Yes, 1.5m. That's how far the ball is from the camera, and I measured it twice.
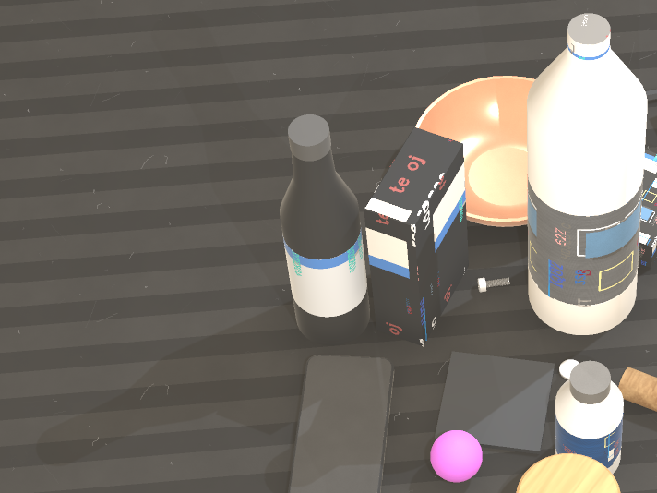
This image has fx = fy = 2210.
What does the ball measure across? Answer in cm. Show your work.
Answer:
Distance from the camera: about 150.0 cm, as given
Edge pixels: (430, 456), (482, 456)
Span in the image = 482 - 430 = 52 px
True span = distance from the camera * span in the image / focal length = 150.0 * 52 / 2210 = 3.5 cm
